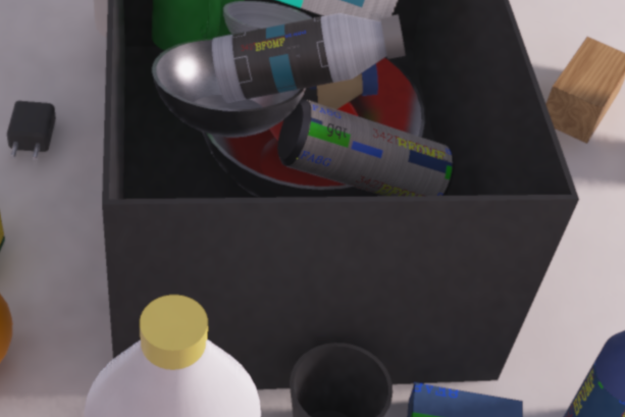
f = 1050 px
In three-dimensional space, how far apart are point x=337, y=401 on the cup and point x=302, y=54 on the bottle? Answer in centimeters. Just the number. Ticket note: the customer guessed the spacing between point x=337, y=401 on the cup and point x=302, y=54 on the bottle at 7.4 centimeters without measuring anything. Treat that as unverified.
26
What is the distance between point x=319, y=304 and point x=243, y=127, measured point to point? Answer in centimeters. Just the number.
14.1
